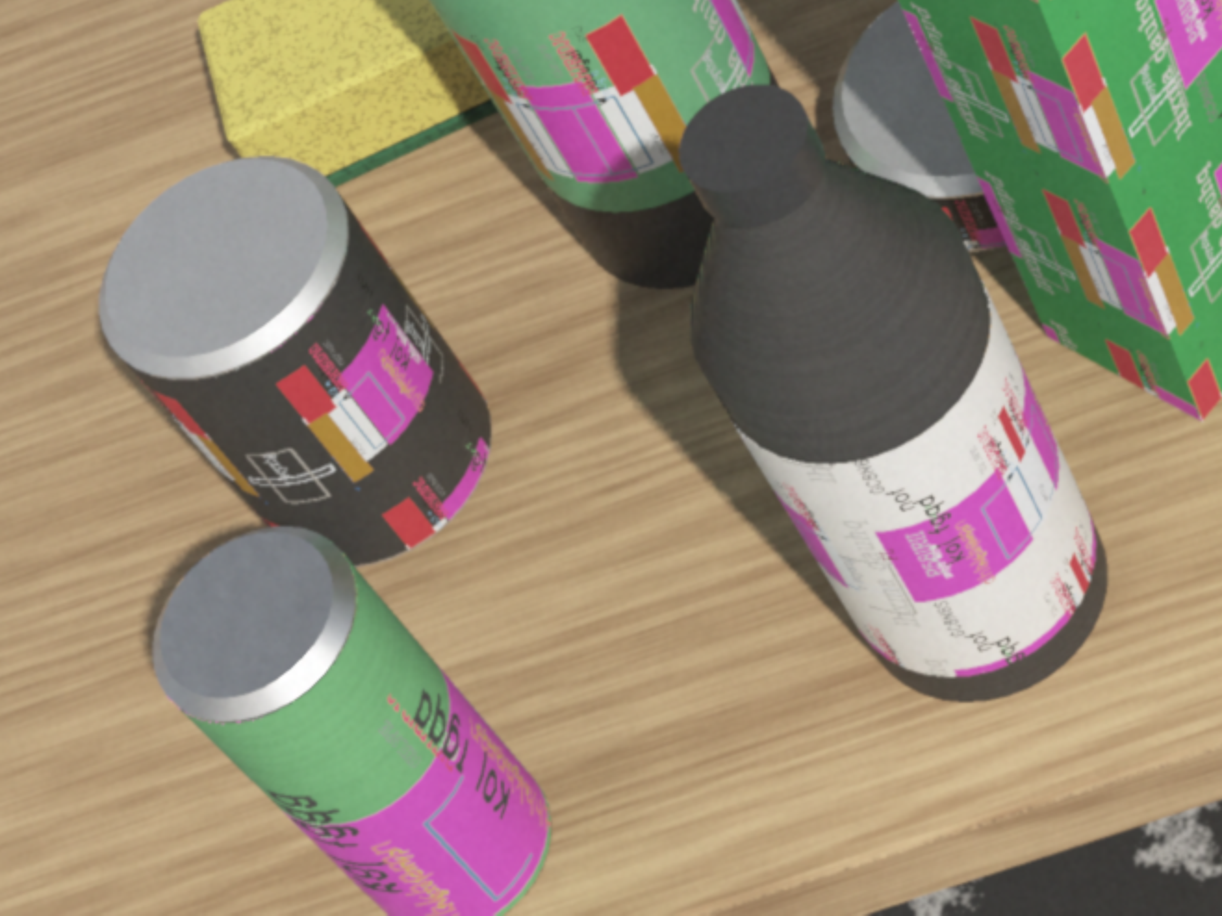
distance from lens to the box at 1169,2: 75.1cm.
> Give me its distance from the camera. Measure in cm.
75.1cm
